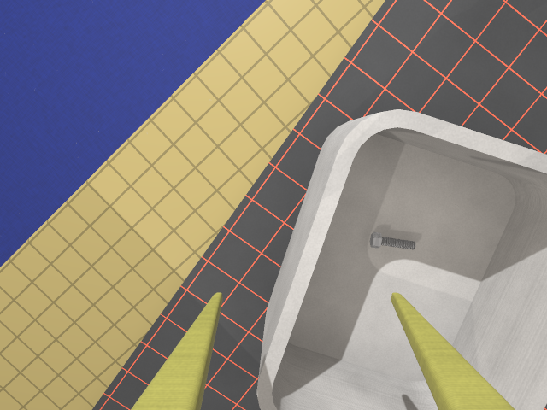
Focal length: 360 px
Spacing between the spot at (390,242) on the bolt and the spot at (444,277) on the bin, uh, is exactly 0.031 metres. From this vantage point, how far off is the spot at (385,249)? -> 0.156 metres
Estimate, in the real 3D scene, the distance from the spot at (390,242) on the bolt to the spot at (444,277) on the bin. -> 0.031 metres
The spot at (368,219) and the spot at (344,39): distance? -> 0.074 metres
